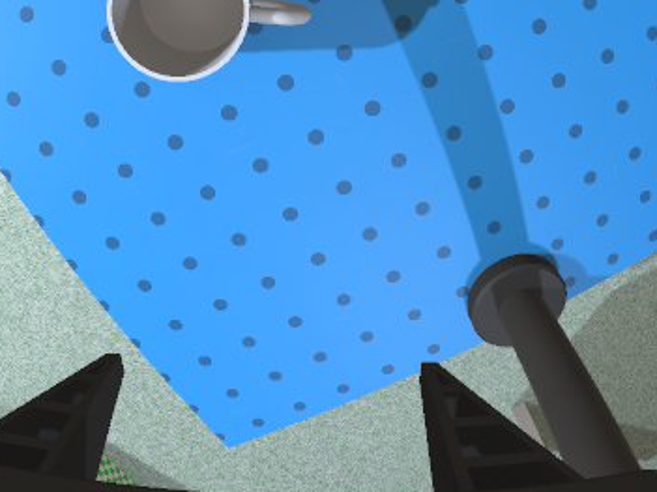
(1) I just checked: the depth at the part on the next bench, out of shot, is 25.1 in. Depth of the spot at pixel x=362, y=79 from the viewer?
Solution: Estimated at 16.3 in.
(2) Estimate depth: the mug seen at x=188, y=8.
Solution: 14.8 in from the camera.
